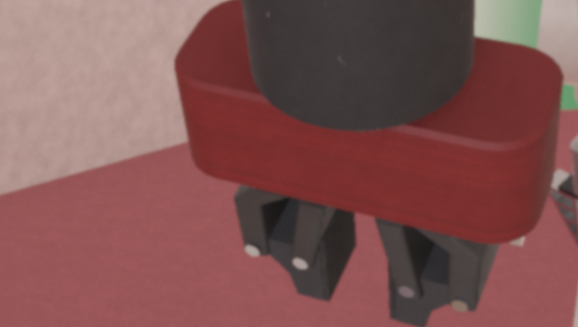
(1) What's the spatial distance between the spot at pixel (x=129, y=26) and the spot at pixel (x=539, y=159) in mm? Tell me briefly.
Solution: Looks like 4292 mm.
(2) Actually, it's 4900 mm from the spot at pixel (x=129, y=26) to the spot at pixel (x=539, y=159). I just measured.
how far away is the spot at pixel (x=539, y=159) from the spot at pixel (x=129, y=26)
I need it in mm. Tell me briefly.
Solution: 4900 mm
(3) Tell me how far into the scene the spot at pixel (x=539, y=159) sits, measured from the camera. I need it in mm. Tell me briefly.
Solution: That's 329 mm.
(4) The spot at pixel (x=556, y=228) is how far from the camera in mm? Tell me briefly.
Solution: 4808 mm from the camera.
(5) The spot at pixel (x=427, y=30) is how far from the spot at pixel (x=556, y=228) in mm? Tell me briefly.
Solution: Straight line: 4625 mm.
